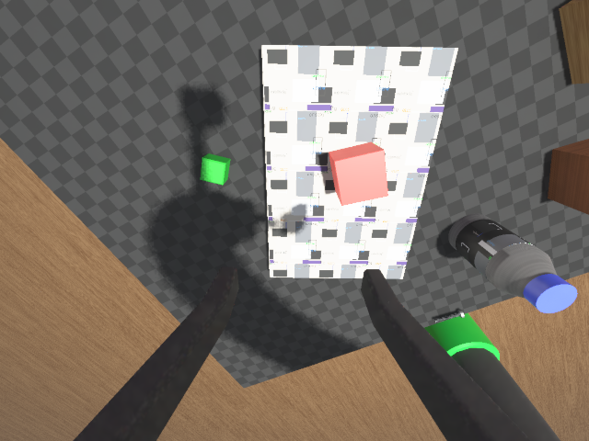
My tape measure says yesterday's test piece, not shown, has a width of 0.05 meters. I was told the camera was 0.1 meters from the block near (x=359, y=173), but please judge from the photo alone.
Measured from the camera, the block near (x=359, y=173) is 0.216 meters away.
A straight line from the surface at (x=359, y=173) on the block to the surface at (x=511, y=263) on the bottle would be 0.157 meters long.
